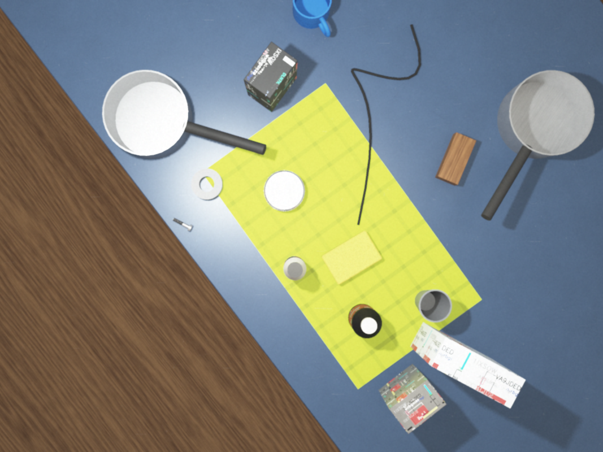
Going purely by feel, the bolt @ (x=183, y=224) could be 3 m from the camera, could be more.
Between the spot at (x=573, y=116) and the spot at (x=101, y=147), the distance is 1.4 m.
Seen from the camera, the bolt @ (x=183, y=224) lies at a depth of 1.6 m.
